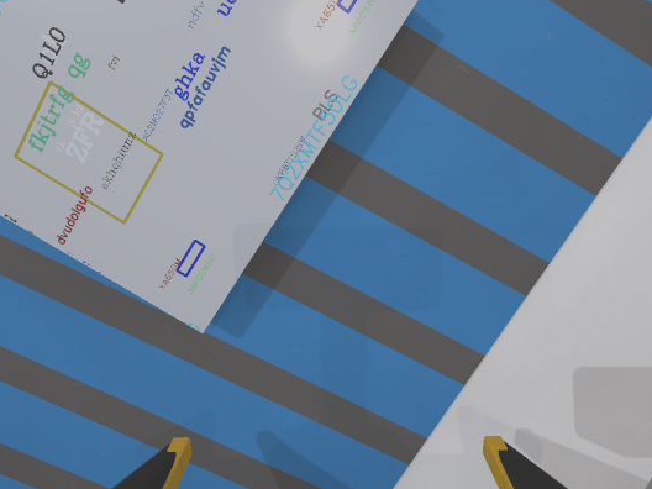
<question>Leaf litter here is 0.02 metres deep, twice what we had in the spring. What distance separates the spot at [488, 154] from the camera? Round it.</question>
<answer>0.16 metres.</answer>
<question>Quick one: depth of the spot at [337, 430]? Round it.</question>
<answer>0.18 metres.</answer>
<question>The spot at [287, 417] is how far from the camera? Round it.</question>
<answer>0.18 metres.</answer>
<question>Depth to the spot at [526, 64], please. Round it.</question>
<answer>0.15 metres.</answer>
